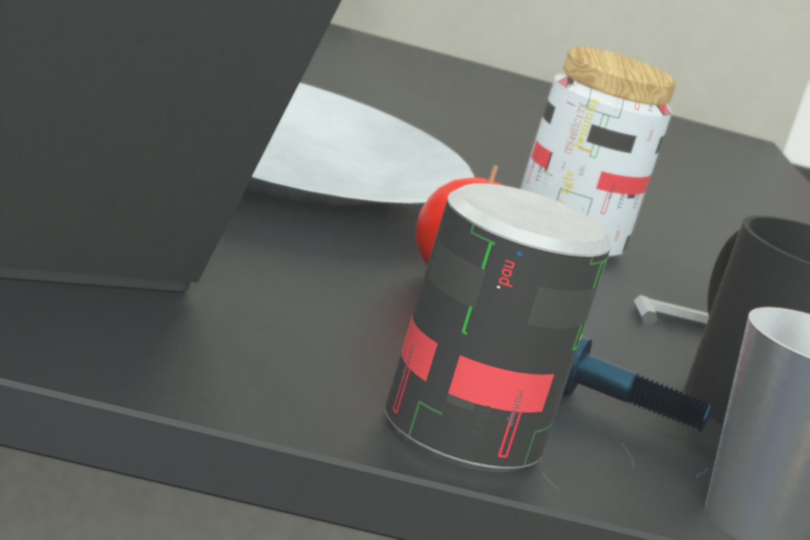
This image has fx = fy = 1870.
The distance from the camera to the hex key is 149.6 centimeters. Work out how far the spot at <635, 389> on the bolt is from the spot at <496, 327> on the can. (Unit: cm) 20.9
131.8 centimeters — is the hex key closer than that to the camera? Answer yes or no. No.
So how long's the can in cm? 17.2
